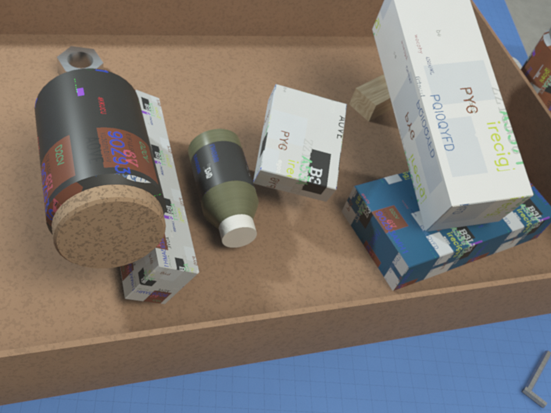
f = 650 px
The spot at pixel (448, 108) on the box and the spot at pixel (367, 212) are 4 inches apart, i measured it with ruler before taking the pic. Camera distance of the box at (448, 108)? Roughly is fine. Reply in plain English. 19 inches from the camera.
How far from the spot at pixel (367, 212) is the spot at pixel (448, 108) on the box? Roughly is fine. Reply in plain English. It's 4 inches.
